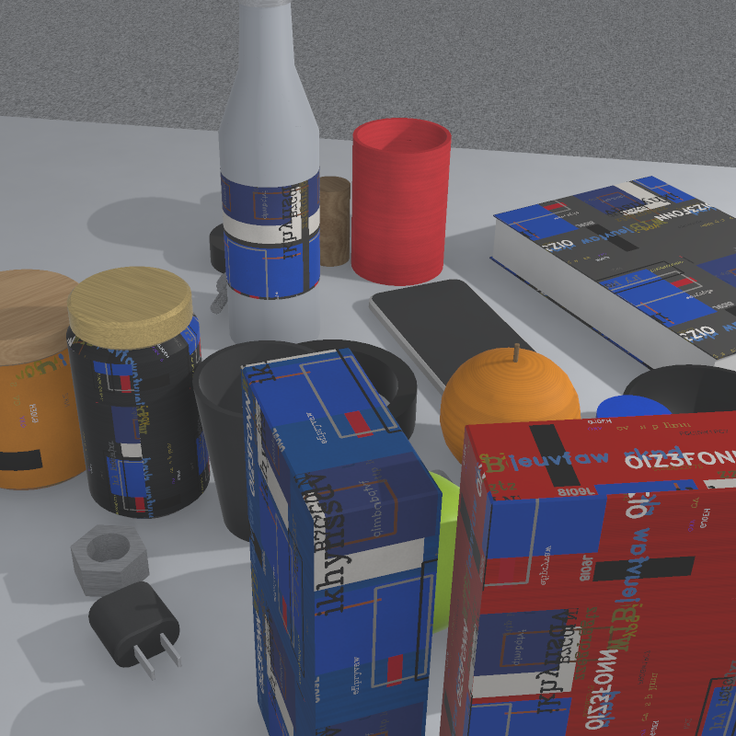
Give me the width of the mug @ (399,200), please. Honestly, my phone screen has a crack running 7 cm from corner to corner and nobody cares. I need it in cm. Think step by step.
Distance ≈ 76.2 cm
Opposite edges: (351, 201), (446, 202)
Size in pixels = √((446 − 351)² + (202 − 201)²) = 95 px
Focal length ≈ 1100 px
True size = distance × size in pixels / focal length = 76.2 × 95 / 1100 = 6.6 cm
